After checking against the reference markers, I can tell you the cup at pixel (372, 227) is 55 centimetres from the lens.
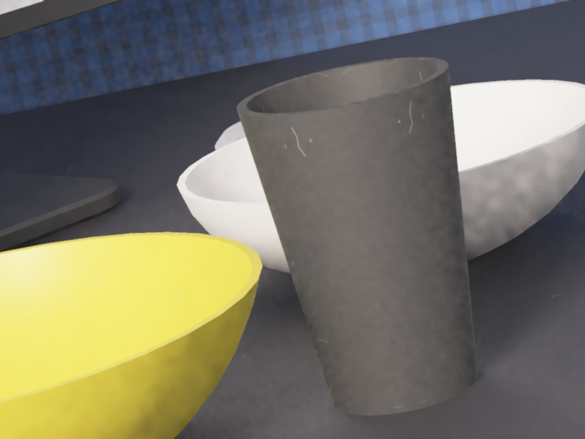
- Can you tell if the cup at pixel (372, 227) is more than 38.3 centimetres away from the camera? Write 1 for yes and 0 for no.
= 1
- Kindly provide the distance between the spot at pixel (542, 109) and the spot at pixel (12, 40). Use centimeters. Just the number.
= 40.7
